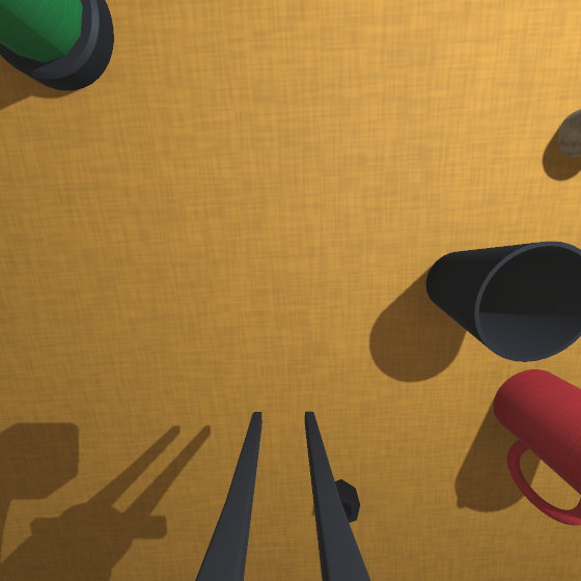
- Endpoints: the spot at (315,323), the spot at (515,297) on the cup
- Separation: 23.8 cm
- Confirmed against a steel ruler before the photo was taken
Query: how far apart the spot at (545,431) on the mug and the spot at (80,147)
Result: I get 65.4 cm.
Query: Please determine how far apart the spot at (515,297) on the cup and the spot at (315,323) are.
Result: The stated value is 23.8 cm.
